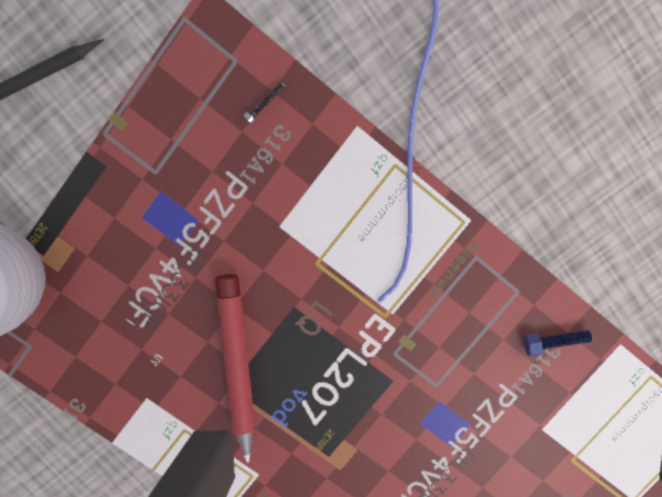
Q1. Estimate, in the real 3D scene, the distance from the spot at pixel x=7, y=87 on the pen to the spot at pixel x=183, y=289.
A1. 146 mm

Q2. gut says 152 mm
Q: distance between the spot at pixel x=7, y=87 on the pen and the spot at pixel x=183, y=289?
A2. 146 mm

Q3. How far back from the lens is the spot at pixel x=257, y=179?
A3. 294 mm

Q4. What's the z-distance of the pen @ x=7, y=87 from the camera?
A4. 290 mm

